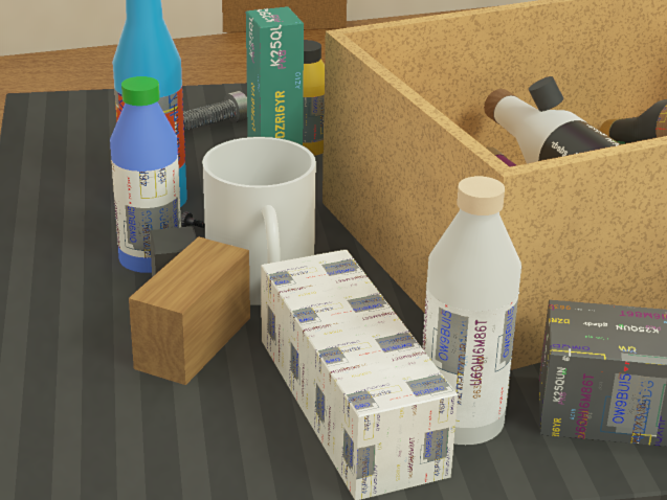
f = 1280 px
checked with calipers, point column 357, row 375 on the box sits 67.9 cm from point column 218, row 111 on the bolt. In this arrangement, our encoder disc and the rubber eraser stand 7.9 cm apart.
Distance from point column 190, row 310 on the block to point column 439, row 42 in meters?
About 0.474 meters.
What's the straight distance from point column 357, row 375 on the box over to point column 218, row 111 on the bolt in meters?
0.679 meters.
